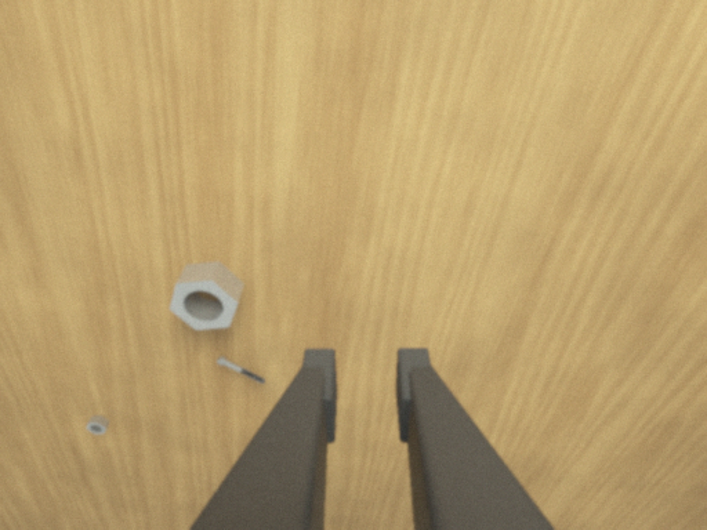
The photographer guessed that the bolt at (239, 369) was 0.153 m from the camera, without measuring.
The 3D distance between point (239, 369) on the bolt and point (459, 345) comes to 0.109 m.
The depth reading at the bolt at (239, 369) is 0.233 m.
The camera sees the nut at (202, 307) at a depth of 0.206 m.
